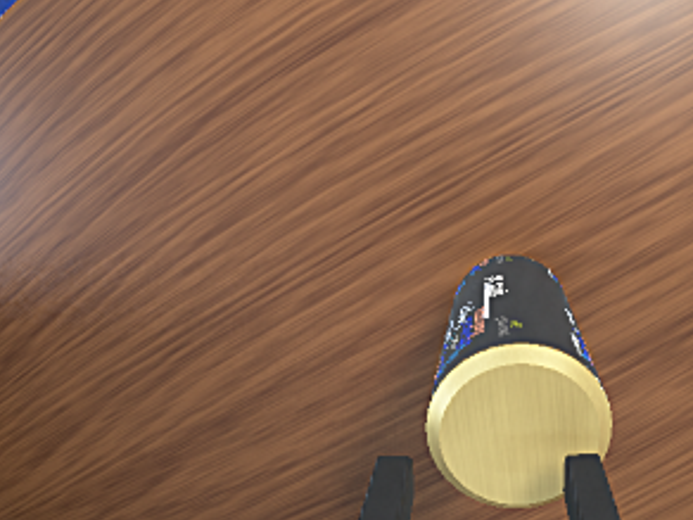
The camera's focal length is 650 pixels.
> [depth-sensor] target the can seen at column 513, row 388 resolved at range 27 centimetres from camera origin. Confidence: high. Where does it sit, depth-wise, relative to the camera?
27 centimetres
